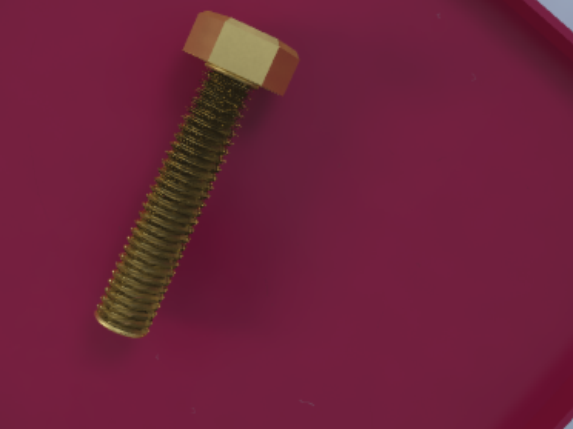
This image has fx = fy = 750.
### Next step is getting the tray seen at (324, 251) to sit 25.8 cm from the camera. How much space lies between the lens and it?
21.9 cm

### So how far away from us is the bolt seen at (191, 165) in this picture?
19.1 cm

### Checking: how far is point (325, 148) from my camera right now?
21.3 cm

